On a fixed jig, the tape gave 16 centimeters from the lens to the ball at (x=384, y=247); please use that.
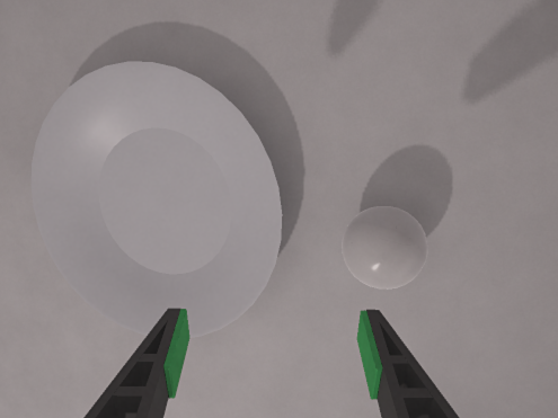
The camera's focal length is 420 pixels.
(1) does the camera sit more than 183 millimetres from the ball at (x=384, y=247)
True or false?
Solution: false
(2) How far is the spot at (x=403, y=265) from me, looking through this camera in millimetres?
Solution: It's 161 millimetres away.
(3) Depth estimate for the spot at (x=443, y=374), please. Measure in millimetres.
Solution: Depth: 201 millimetres.
